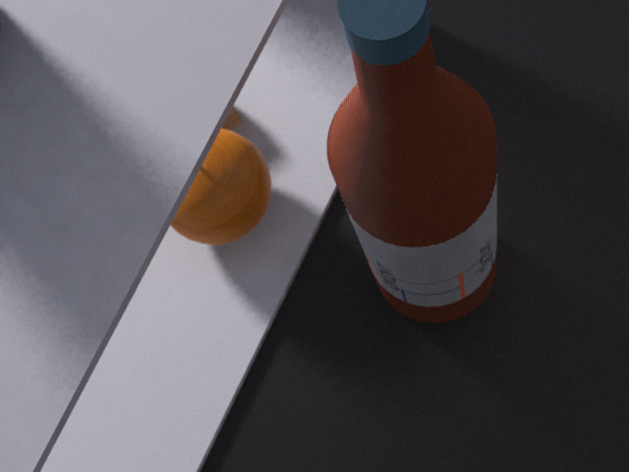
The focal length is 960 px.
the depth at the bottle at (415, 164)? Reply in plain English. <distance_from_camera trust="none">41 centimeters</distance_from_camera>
I'd say 39 centimeters.

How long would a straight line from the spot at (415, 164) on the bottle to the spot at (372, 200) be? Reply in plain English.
It comes to 3 centimeters.

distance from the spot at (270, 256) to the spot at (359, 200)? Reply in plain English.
About 20 centimeters.

